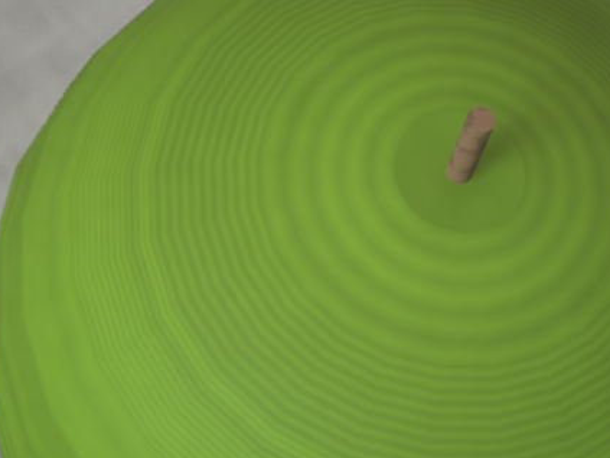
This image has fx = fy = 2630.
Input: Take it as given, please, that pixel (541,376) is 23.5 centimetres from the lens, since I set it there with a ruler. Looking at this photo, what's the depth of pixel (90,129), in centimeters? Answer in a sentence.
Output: It's 25.2 centimetres away.
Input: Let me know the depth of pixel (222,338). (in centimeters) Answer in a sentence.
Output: It's 23.6 centimetres away.
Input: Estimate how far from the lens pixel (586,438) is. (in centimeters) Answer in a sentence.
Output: That's 23.7 centimetres.
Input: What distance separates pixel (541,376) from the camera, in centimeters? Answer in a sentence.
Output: The answer is 23.5 centimetres.
